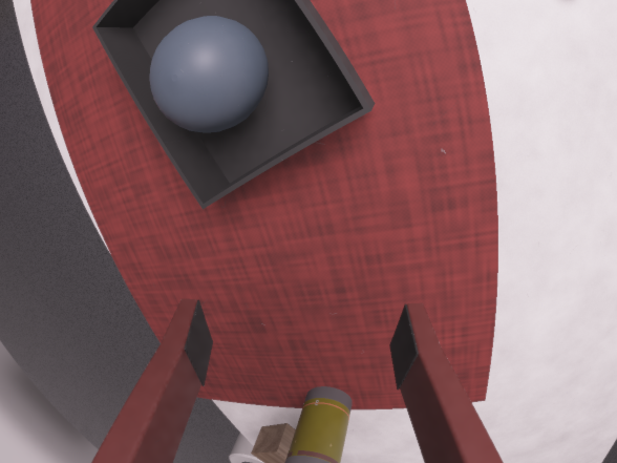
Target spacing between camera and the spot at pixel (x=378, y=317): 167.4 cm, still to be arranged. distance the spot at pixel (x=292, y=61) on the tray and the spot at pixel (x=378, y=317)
20.1 cm
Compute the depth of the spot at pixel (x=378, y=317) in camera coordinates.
26.4 cm
